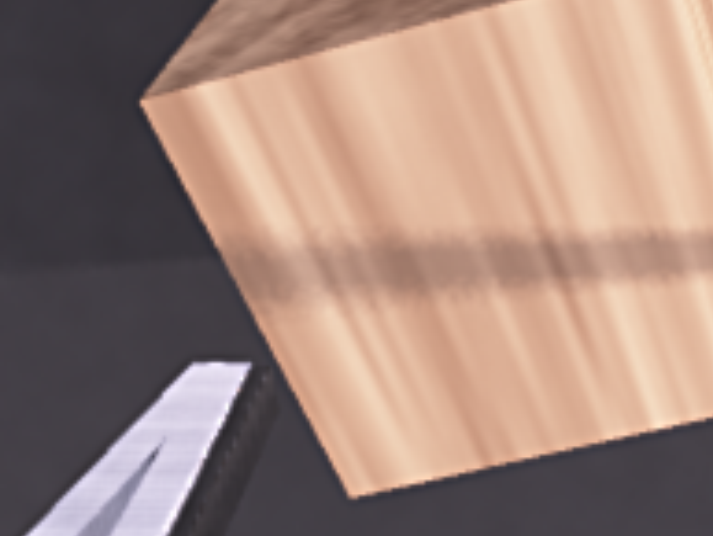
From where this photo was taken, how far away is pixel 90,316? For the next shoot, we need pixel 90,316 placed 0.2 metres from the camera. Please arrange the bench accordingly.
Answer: approx. 0.212 metres
